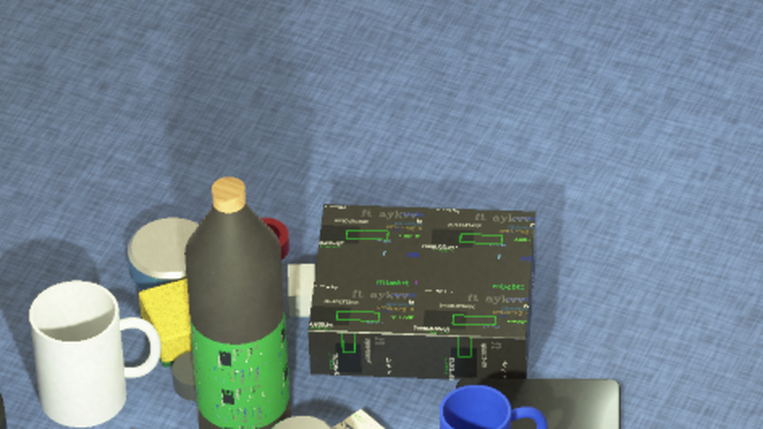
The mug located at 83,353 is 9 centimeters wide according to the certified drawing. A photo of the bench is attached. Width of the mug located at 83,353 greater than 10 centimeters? No
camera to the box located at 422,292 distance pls The depth is 335 centimeters.
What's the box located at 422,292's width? 16 centimeters
